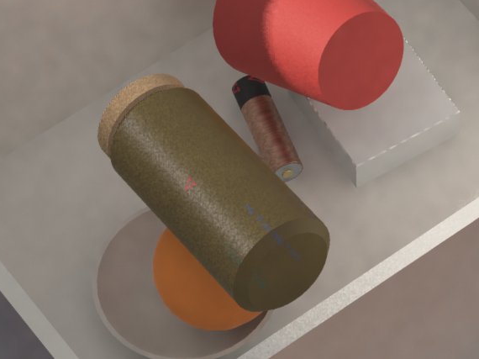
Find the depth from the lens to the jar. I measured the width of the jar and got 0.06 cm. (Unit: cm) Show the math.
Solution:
0.06 cm can't be right, so I'll go by the picture.
True size ≈ 6.5 cm
Edges: (171, 230), (254, 152)
Size in pixels = √((254 - 171)² + (230 - 152)²) = 114 px
Focal length ≈ 3340 px
Distance = focal length × true size / size in pixels = 3340 × 6.5 / 114 = 190.4 cm
